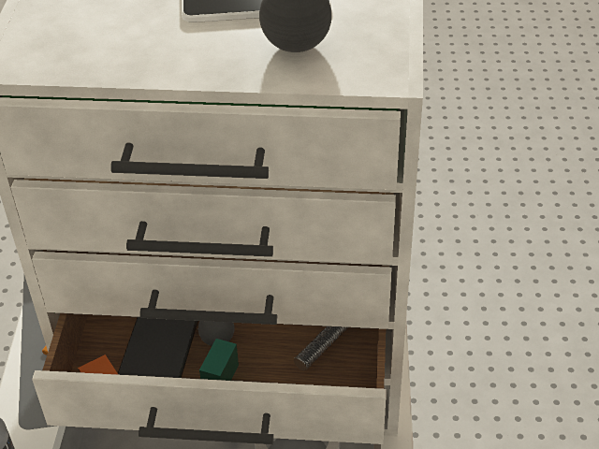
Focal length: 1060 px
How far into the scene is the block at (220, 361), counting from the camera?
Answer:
119.8 centimetres
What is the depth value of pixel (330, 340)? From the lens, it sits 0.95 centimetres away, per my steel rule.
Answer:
Roughly 124.3 centimetres. The 0.95 centimetres figure must have the wrong number or unit.
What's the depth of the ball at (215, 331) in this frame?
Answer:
123.4 centimetres
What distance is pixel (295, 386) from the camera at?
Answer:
111.5 centimetres
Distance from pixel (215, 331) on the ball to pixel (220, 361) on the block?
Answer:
4.8 centimetres
